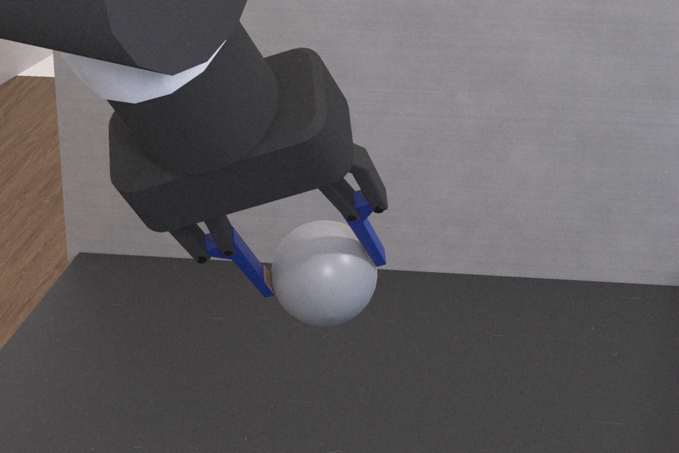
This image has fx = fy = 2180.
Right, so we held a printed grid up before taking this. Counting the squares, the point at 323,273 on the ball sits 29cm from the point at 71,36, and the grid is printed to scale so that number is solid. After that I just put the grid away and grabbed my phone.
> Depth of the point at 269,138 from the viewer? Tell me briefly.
Measured from the camera, the point at 269,138 is 108cm away.
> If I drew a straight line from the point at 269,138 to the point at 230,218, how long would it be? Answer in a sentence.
Measured in 3D, the distance from the point at 269,138 to the point at 230,218 is 99cm.
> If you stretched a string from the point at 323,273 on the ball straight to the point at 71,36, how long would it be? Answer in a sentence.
Measured point to point, the point at 323,273 on the ball and the point at 71,36 are 29cm apart.
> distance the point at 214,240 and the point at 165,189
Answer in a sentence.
Measured in 3D, the distance from the point at 214,240 to the point at 165,189 is 10cm.
